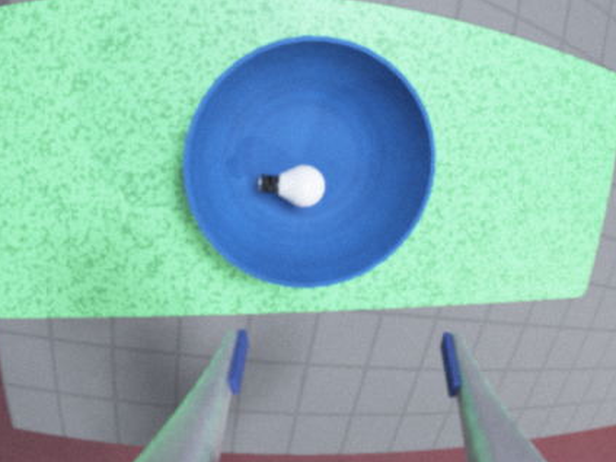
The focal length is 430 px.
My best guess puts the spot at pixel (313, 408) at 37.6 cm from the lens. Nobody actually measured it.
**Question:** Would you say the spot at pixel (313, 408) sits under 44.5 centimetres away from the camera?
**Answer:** Yes

